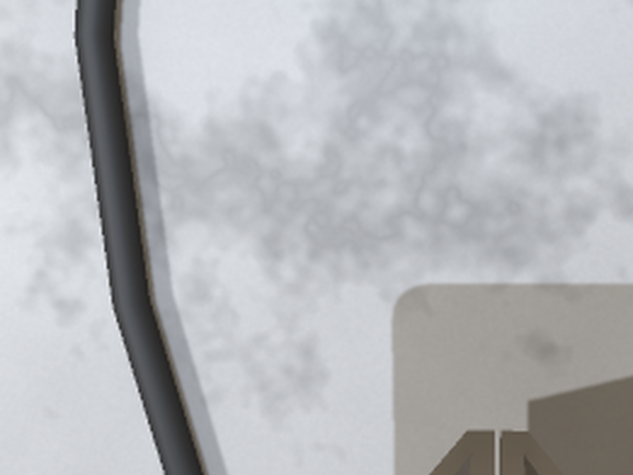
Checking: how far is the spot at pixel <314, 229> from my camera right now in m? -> About 0.149 m.
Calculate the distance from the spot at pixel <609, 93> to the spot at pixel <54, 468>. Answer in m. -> About 0.106 m.
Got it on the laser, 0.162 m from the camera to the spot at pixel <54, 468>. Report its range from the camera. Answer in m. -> 0.162 m.
